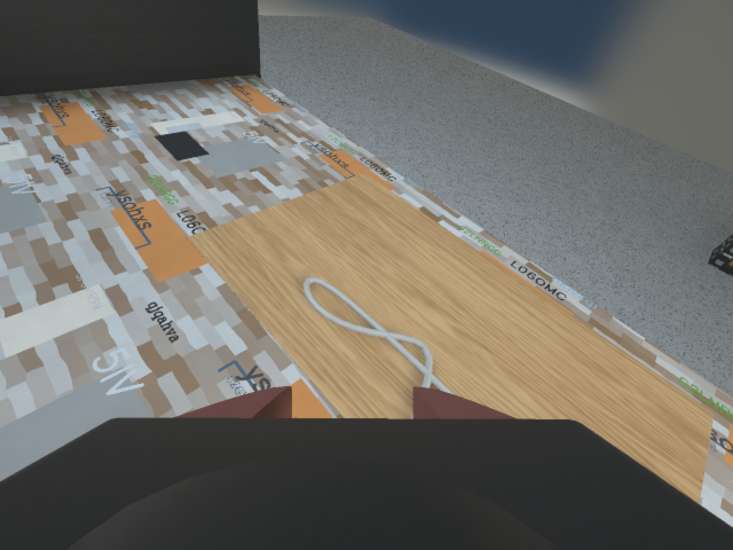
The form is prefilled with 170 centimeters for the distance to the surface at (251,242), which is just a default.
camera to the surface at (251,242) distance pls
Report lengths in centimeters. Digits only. 30.4
